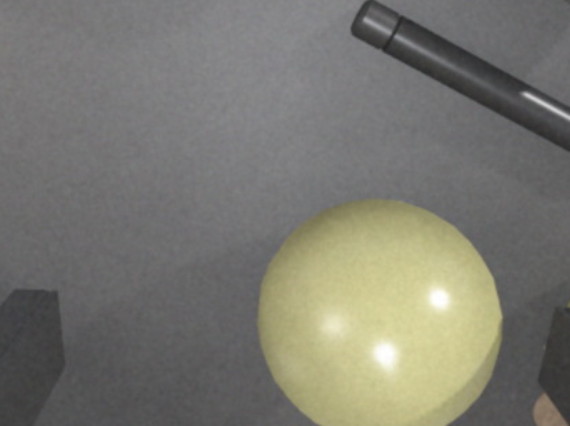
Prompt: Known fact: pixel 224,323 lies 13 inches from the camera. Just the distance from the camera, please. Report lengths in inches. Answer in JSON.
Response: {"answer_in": 13}

